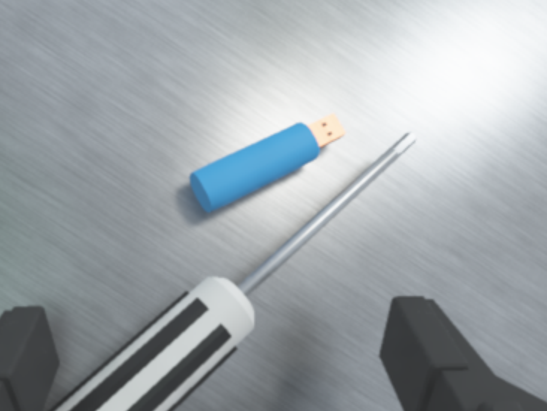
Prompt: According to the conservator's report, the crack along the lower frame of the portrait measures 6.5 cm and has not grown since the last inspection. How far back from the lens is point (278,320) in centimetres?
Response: Looks like 13.4 cm.

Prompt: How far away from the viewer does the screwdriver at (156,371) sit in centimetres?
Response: I'd say 10.1 cm.

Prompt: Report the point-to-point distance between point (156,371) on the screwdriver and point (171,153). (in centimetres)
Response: Around 6.7 cm.

